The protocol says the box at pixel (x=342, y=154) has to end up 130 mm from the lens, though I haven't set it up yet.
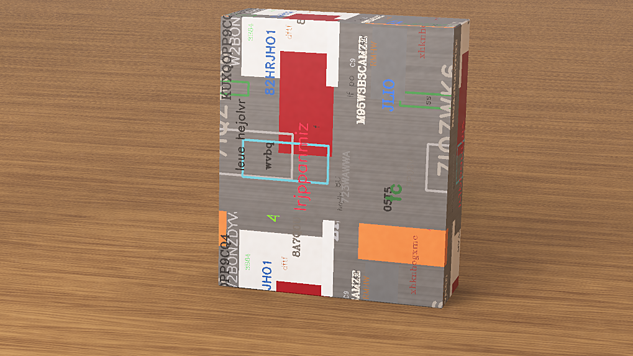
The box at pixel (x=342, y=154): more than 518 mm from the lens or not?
Yes
